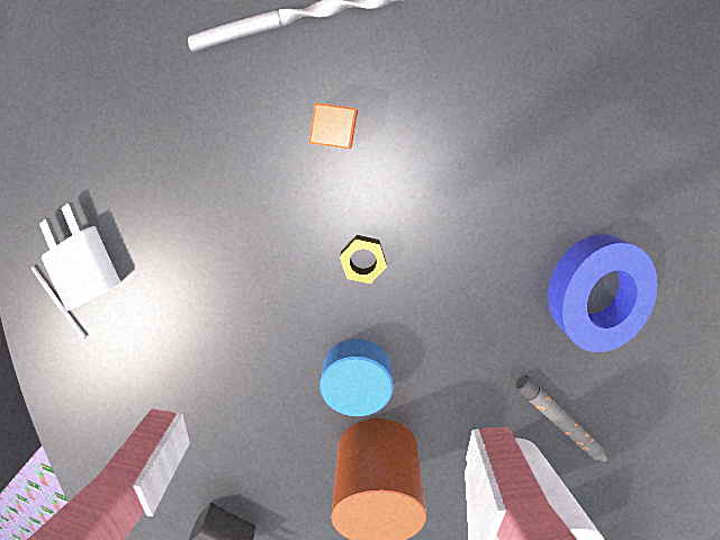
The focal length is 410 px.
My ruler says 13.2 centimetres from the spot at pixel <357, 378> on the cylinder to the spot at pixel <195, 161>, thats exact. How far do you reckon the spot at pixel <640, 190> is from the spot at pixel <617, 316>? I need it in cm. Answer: 6.9 centimetres
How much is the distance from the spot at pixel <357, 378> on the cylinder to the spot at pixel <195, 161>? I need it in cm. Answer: 13.2 centimetres
